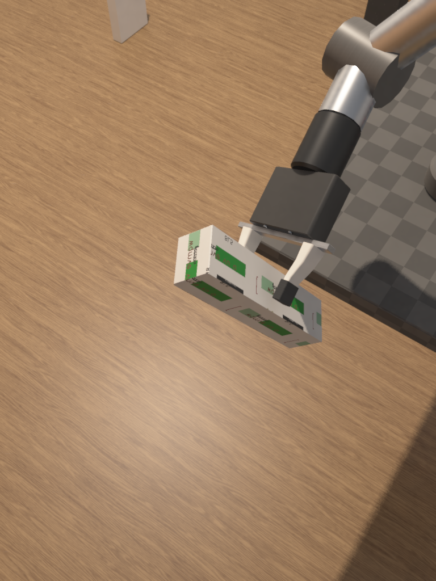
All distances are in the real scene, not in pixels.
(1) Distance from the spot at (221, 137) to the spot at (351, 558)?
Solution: It's about 135.6cm.
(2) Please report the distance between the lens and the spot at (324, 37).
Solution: It's 228.5cm away.
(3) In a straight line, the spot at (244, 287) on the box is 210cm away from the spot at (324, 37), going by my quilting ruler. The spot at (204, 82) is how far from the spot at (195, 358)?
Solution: 114cm
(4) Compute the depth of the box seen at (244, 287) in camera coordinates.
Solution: It's 52.3cm away.
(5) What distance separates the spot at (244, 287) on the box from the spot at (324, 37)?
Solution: 210cm
